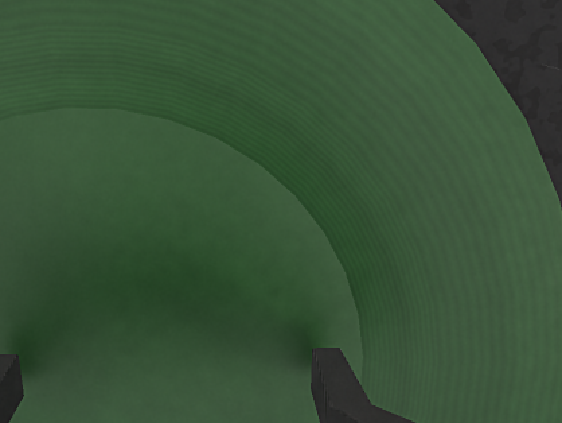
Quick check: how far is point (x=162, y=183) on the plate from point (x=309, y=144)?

about 4 centimeters

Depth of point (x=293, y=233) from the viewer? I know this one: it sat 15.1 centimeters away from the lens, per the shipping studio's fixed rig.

15.1 centimeters

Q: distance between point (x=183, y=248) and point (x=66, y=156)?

about 3.9 centimeters

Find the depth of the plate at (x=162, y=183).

about 14.3 centimeters

